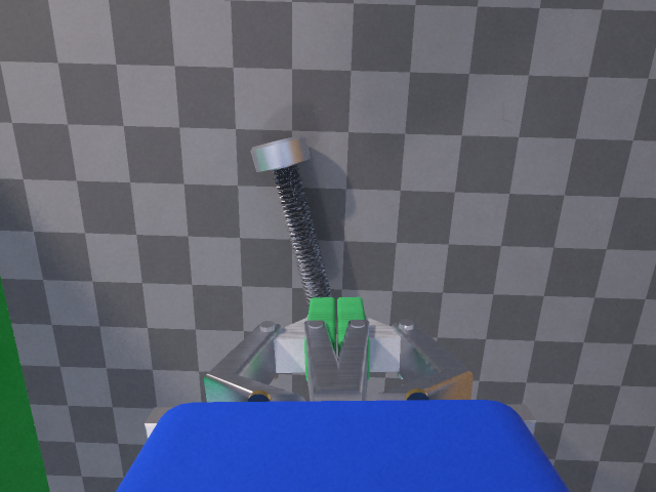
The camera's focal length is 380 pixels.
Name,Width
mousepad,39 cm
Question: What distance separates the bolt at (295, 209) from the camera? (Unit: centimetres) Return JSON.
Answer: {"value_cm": 20.7}

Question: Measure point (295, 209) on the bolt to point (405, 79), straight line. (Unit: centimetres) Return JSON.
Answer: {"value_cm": 9.3}

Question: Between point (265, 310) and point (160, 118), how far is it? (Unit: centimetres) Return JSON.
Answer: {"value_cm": 13.1}

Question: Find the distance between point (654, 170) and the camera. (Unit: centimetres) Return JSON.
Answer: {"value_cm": 21.8}

